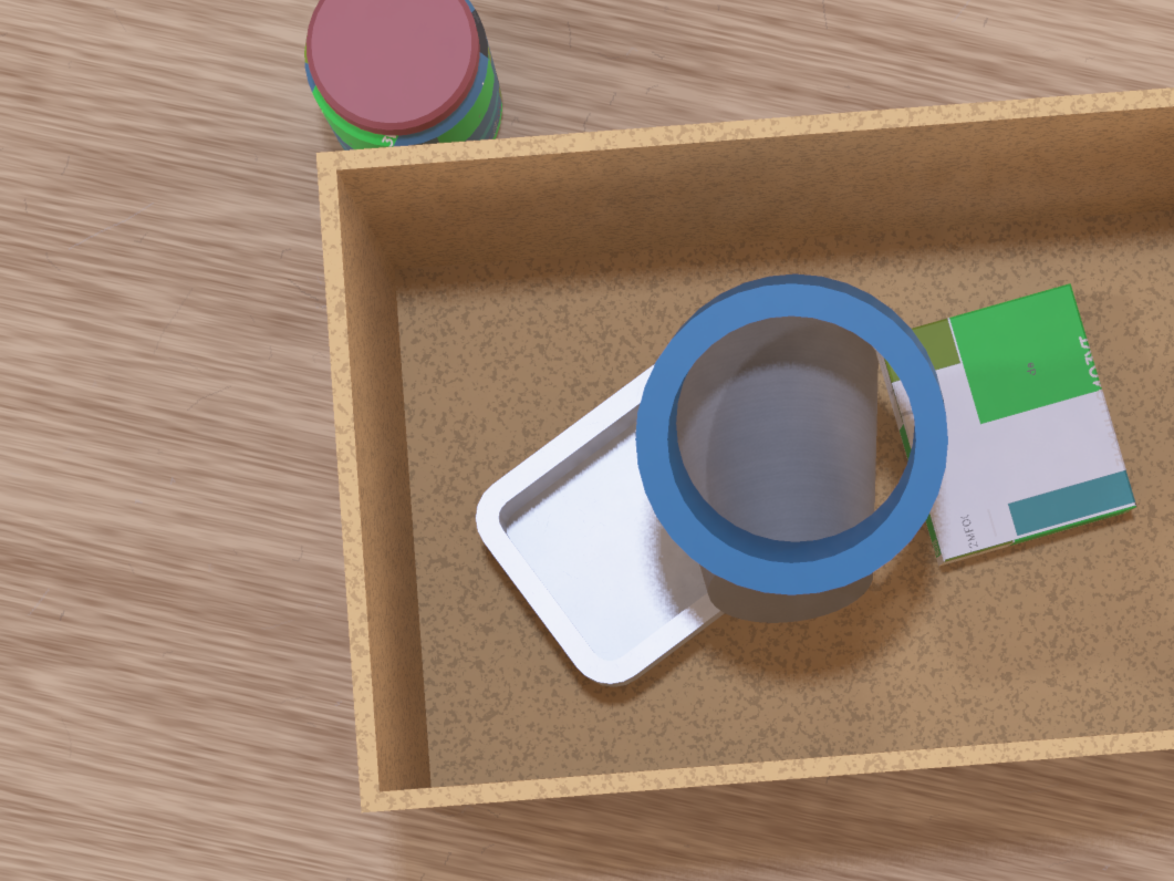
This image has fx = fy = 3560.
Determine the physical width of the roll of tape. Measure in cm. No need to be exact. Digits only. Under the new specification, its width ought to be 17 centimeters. 10
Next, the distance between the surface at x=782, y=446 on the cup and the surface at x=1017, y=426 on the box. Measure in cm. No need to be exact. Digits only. 14
